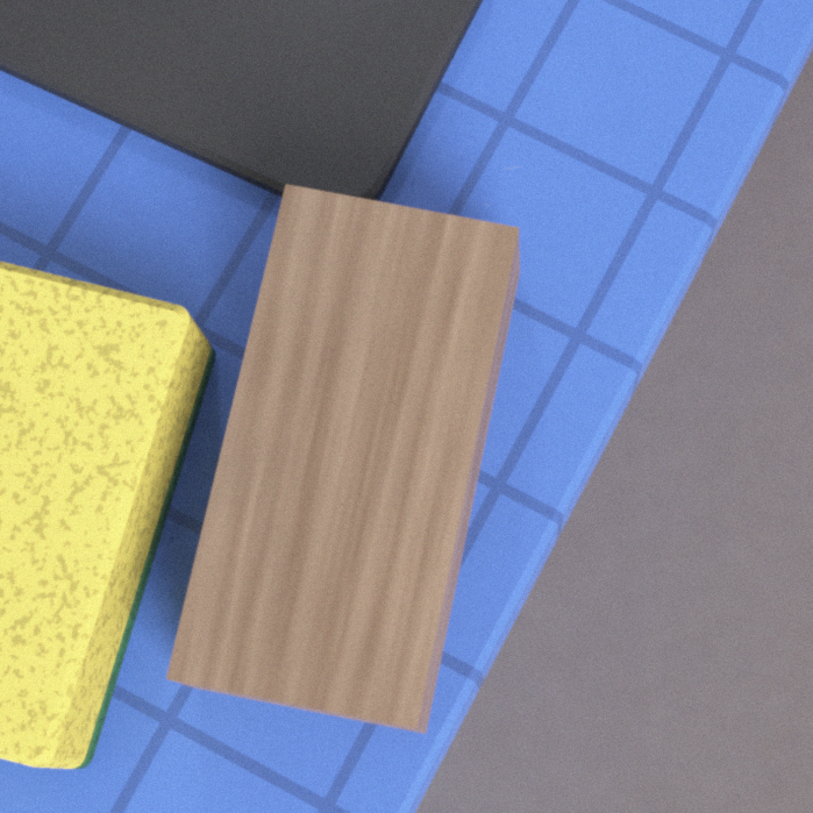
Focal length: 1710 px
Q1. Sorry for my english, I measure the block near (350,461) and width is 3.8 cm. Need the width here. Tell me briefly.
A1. 3.8 cm, going by the figure you gave.

